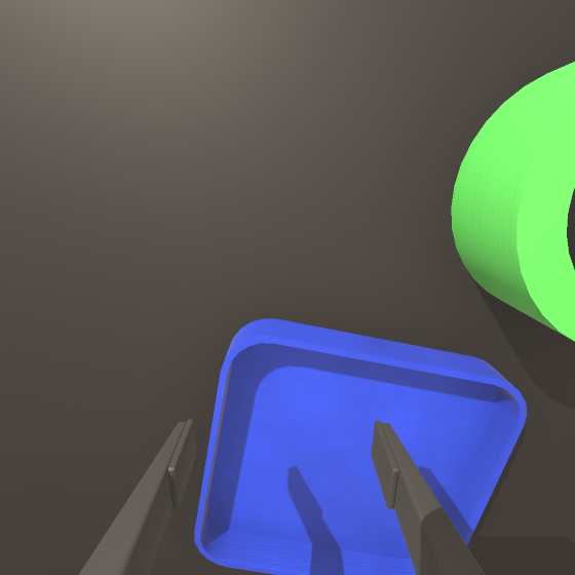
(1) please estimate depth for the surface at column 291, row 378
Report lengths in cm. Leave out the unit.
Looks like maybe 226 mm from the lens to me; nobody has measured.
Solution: 17.9
